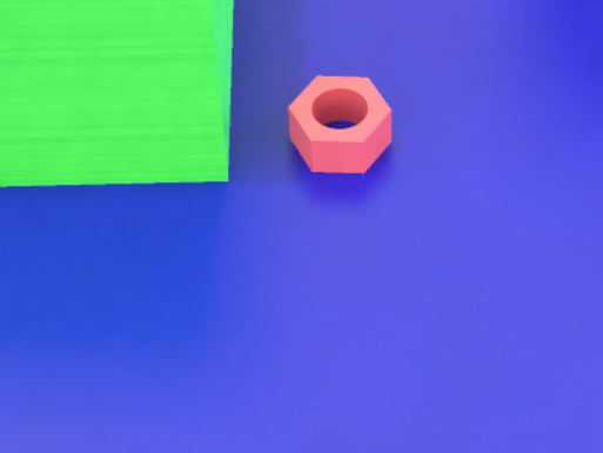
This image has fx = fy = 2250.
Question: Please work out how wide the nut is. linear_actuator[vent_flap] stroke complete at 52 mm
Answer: About 22 mm

